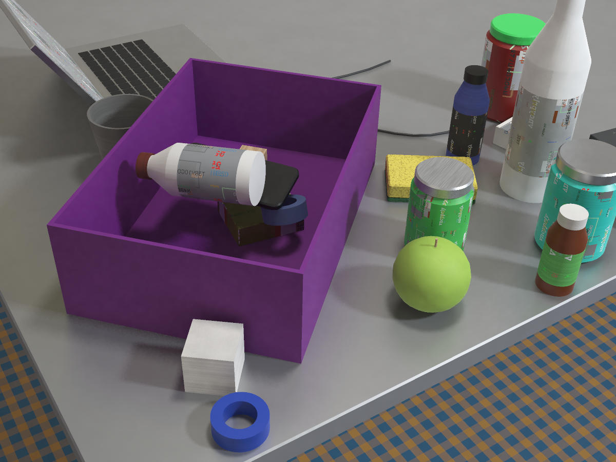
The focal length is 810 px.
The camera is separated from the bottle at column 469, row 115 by 105.7 centimetres.
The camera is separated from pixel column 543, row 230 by 94.9 centimetres.
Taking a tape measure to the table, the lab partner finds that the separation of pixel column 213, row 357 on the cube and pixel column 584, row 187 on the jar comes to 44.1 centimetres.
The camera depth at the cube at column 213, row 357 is 75.3 centimetres.
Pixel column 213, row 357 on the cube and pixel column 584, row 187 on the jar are 44.1 centimetres apart.
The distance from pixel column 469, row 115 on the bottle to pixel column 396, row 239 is 20.8 centimetres.
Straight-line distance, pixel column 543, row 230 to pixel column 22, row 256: 60.6 centimetres.
